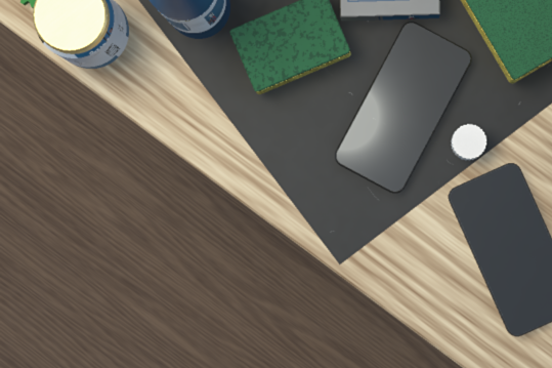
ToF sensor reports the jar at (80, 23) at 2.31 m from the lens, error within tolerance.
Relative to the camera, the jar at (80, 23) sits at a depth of 2.31 m.
